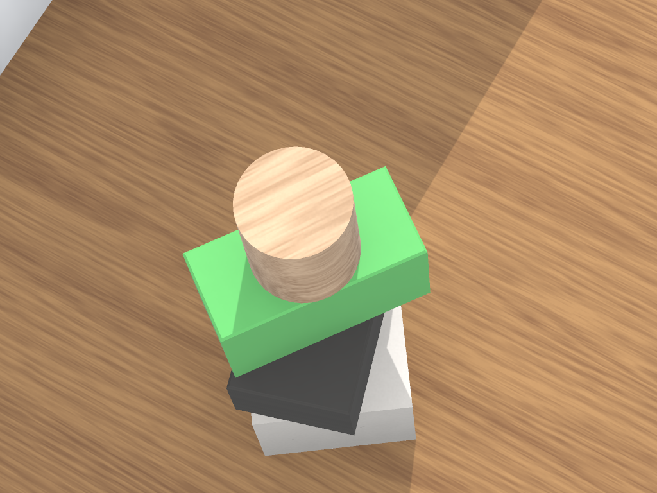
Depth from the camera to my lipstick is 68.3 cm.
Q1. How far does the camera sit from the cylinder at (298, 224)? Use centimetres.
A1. about 48.9 cm

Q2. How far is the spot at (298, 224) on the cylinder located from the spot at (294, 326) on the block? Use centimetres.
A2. about 5 cm

